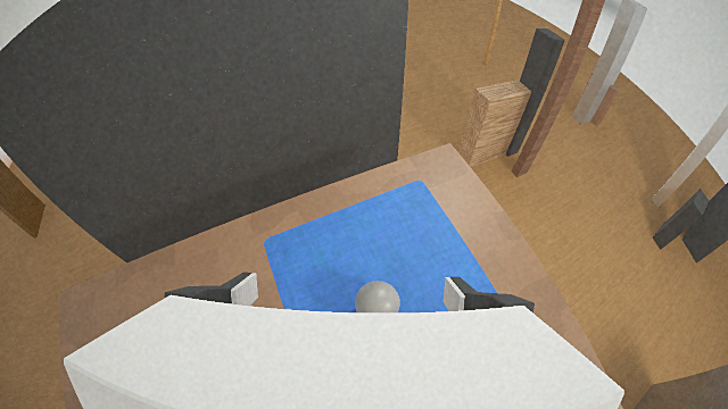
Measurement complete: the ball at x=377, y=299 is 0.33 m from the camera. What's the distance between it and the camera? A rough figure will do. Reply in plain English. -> The camera is separated from the ball at x=377, y=299 by 0.33 m.
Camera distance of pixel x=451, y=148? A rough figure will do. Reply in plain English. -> Relative to the camera, pixel x=451, y=148 sits at a depth of 0.54 m.
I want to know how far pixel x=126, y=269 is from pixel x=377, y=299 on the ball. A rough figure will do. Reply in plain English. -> A straight line from pixel x=377, y=299 on the ball to pixel x=126, y=269 would be 0.44 m long.
